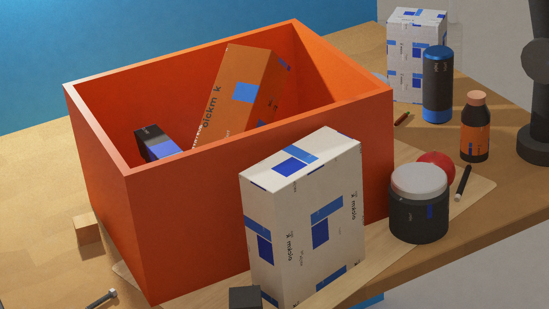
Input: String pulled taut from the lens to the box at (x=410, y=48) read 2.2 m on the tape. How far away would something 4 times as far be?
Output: That would be 8.8 m.
